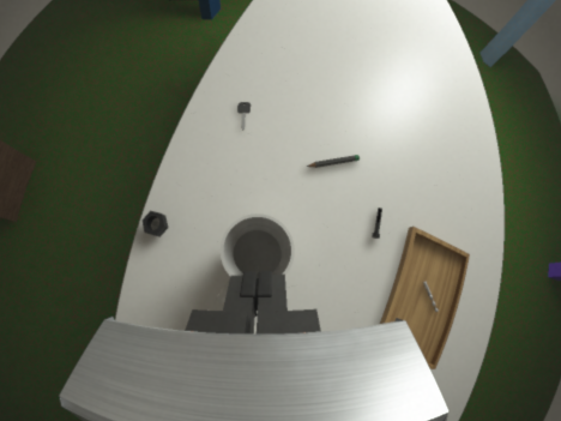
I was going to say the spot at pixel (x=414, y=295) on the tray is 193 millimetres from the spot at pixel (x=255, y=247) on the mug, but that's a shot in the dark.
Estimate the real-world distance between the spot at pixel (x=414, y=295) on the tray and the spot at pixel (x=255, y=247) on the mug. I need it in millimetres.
258 millimetres
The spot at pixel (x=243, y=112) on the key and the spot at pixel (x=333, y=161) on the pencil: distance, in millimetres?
161 millimetres
